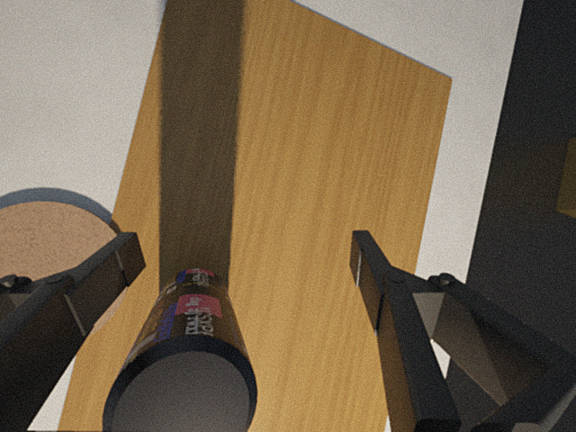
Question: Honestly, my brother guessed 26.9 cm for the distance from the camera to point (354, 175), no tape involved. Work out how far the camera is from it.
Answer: About 26.7 cm

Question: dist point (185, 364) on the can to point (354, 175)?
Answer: About 21.7 cm

